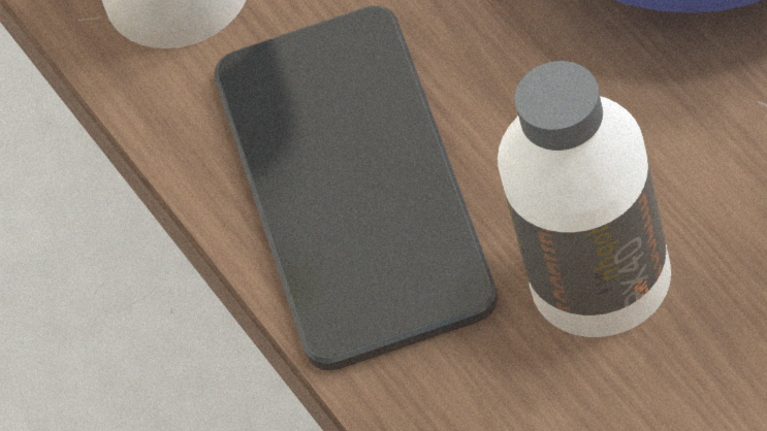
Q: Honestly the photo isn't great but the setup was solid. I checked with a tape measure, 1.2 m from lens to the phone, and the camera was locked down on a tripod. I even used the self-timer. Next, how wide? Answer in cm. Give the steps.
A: Distance from the camera = 120.0 cm (as stated)
Opposite edges: (261, 218), (447, 156)
Span in pixels = √((447 - 261)² + (218 - 156)²) = 196 px
Focal length ≈ 4420 px
Real span = distance from the camera × span in pixels / focal length = 120.0 × 196 / 4420 = 5.3 cm
